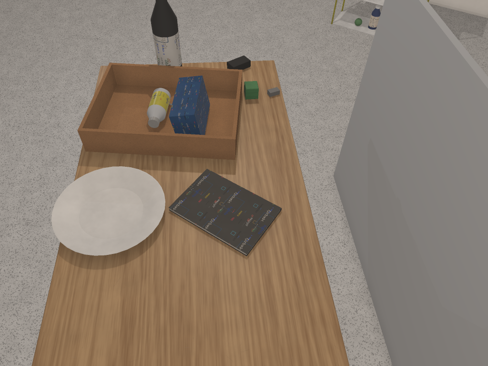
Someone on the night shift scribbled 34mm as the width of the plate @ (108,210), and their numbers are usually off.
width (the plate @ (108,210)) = 252mm
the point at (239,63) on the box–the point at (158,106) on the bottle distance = 344mm
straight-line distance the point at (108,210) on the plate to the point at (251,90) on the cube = 549mm
